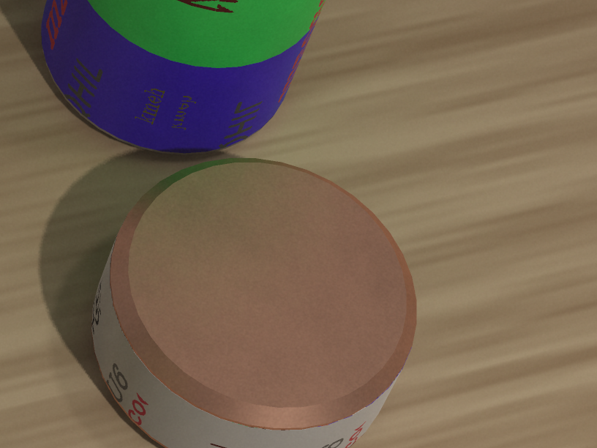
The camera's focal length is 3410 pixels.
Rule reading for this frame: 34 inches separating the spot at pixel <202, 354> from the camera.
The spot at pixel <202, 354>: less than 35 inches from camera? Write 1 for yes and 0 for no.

1

